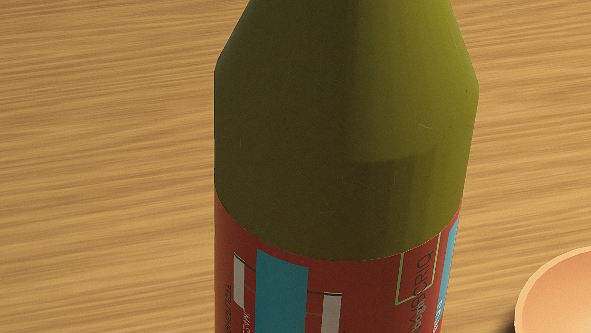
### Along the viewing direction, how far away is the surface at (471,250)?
~22.3 inches

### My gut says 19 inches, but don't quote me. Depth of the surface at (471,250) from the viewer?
~22.3 inches

